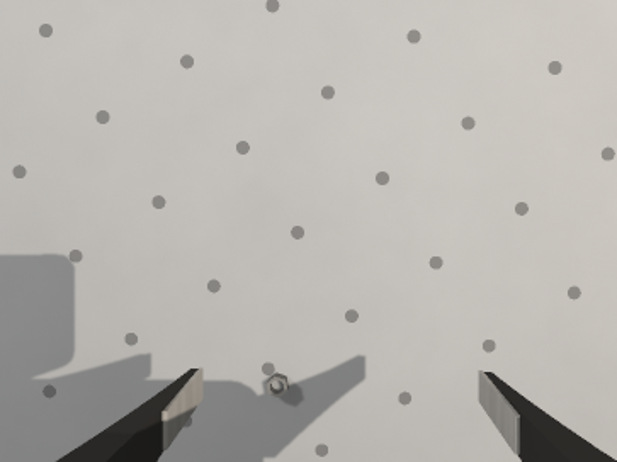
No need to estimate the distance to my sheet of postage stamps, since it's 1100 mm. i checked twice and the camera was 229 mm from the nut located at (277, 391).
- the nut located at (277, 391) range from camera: 229 mm
